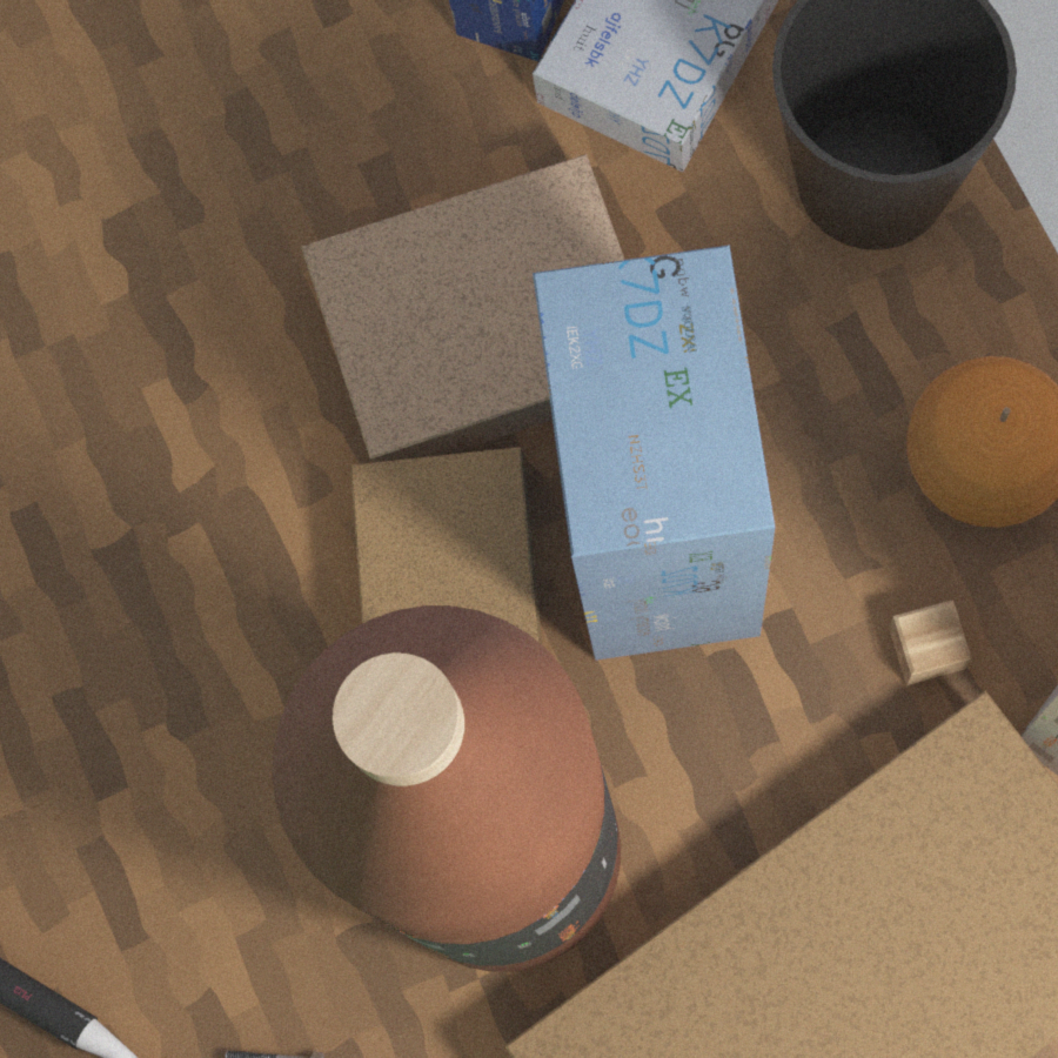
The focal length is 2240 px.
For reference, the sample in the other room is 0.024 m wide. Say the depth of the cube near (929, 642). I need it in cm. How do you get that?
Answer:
Physical span: about 2.5 cm
Edges: (897, 652), (962, 632)
Span in pixels = sqrt((962 - 897)^2 + (652 - 632)^2) = 68 px
Distance = focal length * physical span / span in pixels = 2240 * 2.5 / 68 = 82.4 cm
